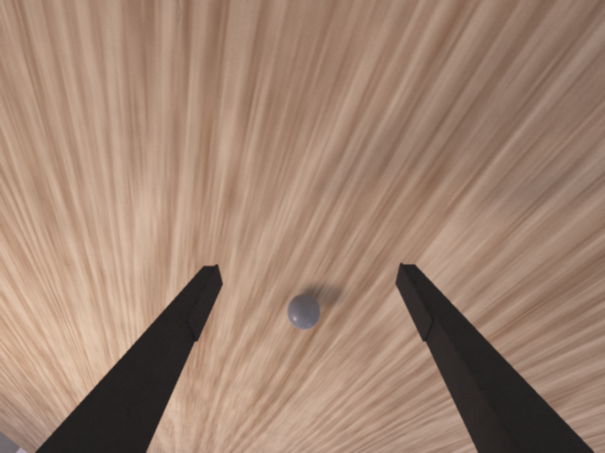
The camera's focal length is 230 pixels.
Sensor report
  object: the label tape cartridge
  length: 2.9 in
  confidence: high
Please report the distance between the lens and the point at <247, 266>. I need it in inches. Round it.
7 in
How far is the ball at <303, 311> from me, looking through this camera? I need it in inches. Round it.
7 in
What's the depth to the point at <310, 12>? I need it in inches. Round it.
4 in
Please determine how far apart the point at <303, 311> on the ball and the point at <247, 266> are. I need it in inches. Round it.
2 in
